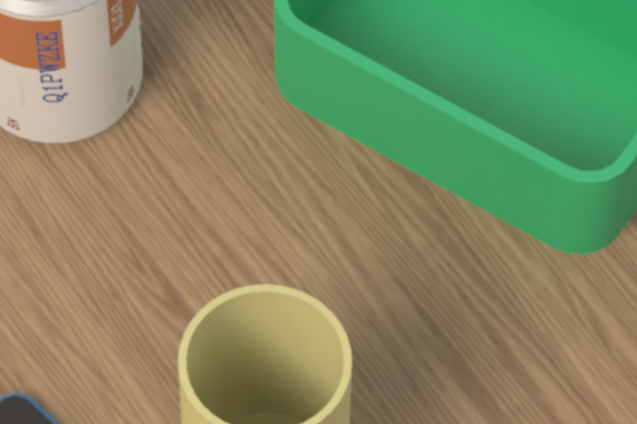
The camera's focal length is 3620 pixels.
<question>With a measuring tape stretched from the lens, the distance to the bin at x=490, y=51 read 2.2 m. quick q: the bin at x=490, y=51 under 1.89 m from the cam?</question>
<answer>No.</answer>
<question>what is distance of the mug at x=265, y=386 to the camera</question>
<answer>The depth is 2.05 m.</answer>
